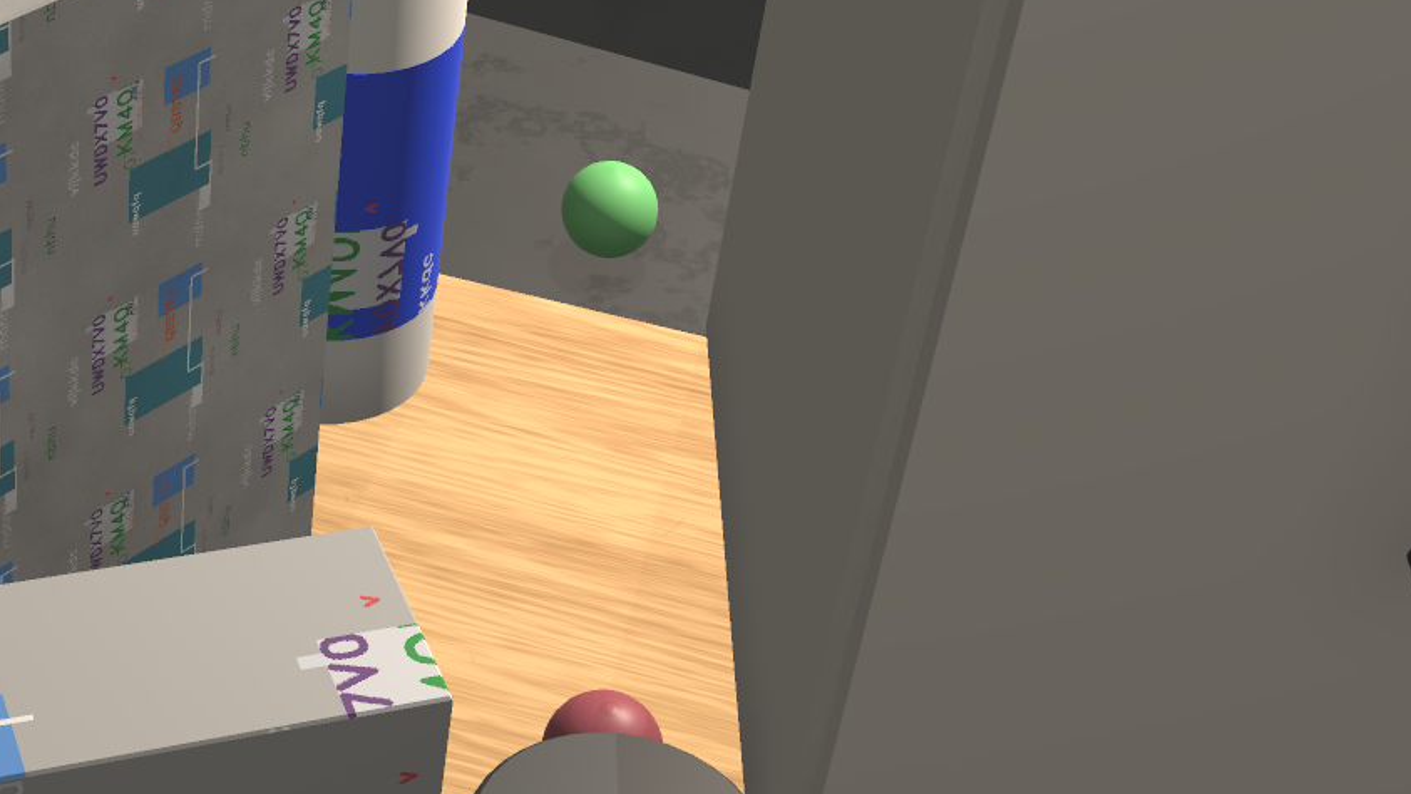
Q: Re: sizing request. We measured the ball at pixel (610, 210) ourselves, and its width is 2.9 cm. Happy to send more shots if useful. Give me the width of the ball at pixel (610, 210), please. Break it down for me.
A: Actual size ~ 2.9 cm, as given
No estimate is needed, so the answer is 2.9 cm.
